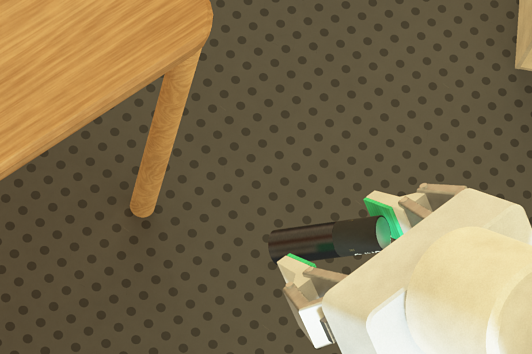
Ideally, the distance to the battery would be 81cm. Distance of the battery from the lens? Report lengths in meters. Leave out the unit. 1.28
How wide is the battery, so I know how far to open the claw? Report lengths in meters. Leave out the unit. 0.02
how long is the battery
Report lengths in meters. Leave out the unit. 0.07
